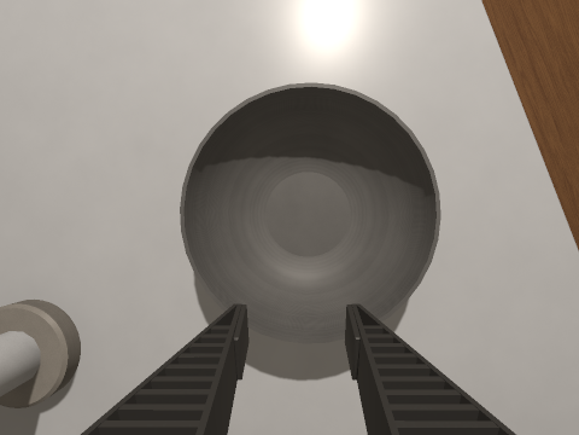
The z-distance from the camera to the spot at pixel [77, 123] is 31.4cm.
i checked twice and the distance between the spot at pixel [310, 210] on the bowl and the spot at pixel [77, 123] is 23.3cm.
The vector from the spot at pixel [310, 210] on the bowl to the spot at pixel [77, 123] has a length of 23.3cm.
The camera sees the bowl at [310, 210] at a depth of 30.4cm.
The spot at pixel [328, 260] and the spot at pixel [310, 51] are 19.1cm apart.
